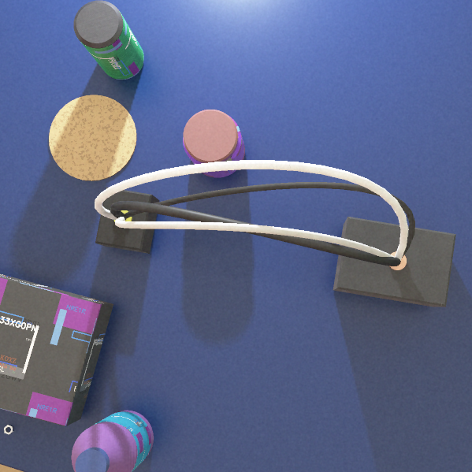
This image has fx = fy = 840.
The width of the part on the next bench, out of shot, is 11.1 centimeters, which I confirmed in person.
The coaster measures 10.4 centimeters across.
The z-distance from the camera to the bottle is 82.8 centimeters.
